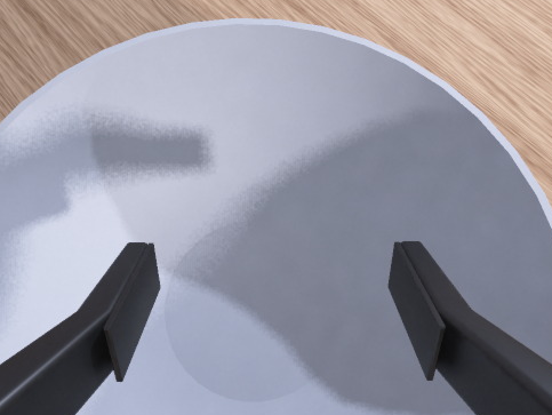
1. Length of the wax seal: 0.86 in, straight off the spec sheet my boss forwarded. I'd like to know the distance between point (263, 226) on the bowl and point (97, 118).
3.3 in
